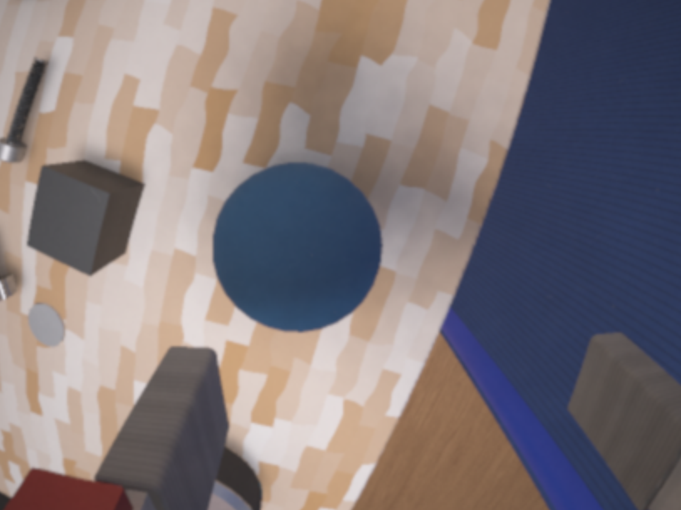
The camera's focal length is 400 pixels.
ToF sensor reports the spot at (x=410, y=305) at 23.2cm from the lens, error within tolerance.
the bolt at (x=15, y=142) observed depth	17.7cm
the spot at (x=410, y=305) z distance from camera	23.2cm
